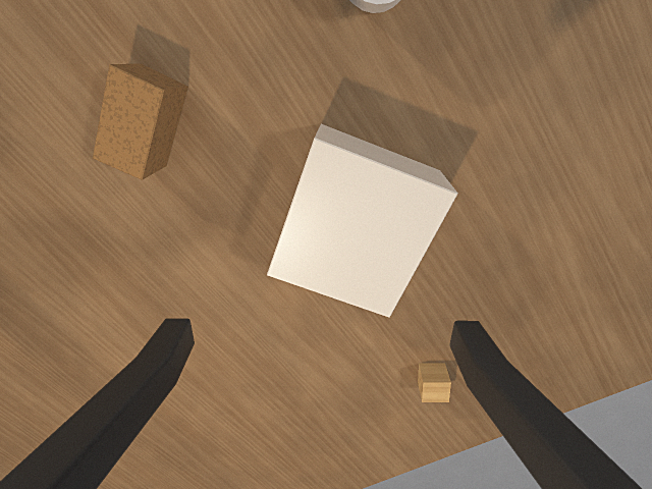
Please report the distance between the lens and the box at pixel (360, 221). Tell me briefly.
Its depth is about 9.6 in.
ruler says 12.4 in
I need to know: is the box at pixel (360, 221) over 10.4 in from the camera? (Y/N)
Y
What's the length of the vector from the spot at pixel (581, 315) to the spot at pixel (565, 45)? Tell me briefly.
I get 11.1 in.
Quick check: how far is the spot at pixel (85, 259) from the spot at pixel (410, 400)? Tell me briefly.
I get 17 in.
